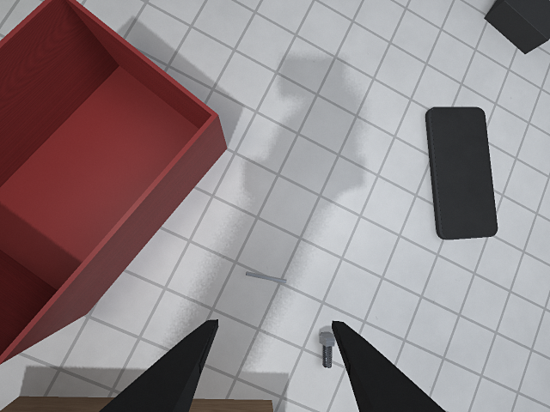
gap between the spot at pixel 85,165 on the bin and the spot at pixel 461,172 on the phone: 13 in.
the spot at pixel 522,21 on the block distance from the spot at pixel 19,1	17.8 in
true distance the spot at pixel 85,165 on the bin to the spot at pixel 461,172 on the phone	13 in
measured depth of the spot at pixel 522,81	9.6 in
